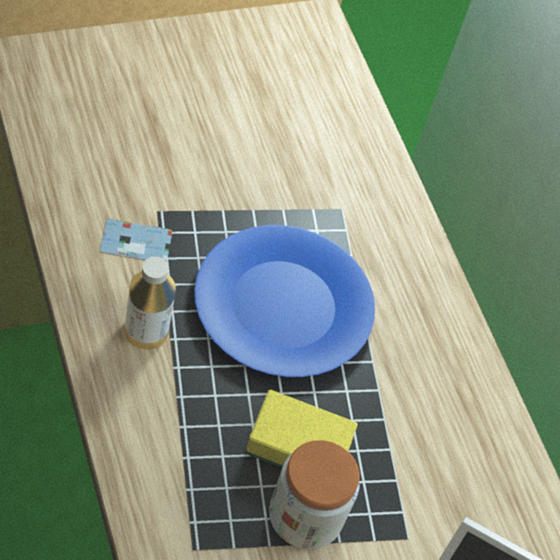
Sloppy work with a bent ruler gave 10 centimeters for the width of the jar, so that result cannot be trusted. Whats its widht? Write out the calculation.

Depth ≈ 146.9 cm
Endpoints: (278, 480), (350, 508)
Span in pixels = √((350 − 278)² + (508 − 480)²) = 77 px
Focal length ≈ 1360 px
Real span = depth × span in pixels ÷ focal length = 146.9 × 77 ÷ 1360 = 8.3 cm
